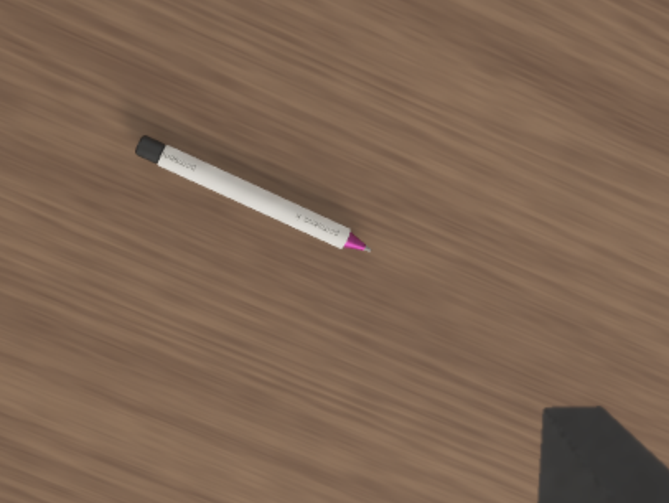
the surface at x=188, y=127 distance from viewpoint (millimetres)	323
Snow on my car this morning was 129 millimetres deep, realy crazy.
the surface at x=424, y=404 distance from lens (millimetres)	362
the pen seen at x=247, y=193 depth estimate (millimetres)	323
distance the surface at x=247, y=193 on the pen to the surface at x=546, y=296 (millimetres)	133
